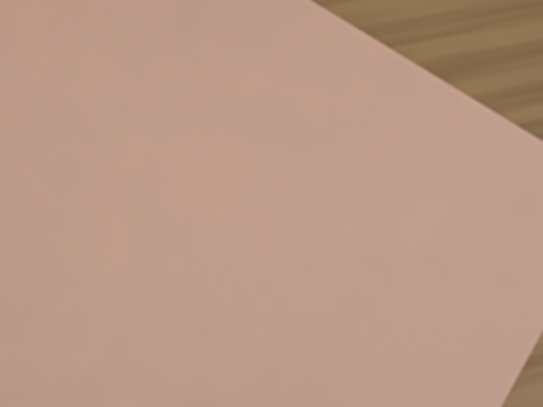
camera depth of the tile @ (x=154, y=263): 6 inches
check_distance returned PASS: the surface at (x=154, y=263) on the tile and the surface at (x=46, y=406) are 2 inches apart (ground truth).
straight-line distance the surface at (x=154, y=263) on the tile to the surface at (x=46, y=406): 2 inches
